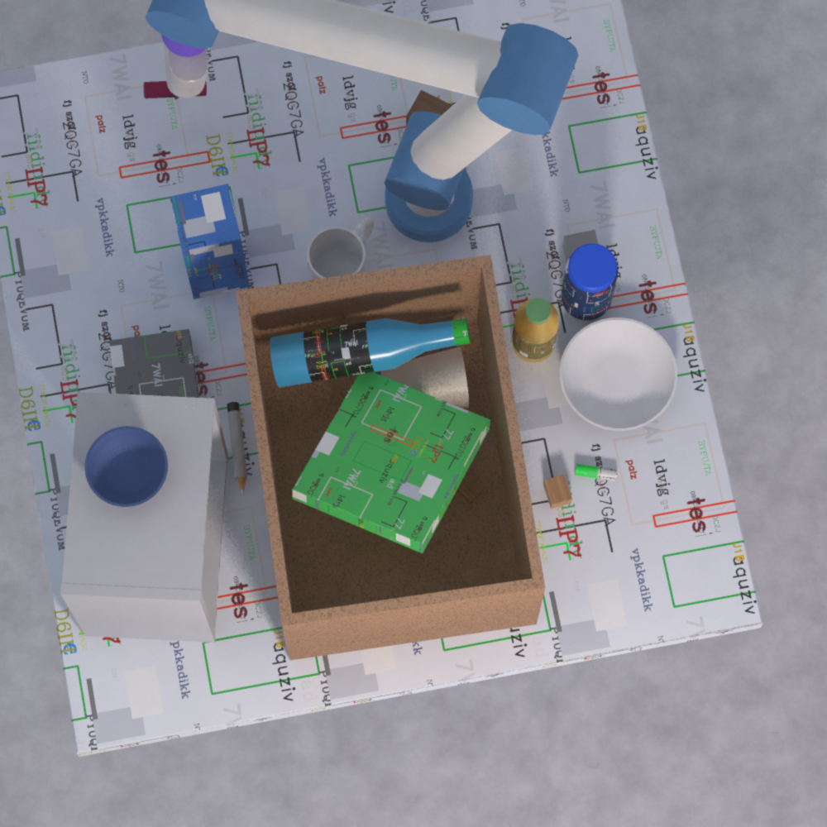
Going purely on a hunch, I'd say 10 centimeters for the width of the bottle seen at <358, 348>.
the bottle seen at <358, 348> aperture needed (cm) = 6
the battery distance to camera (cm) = 341
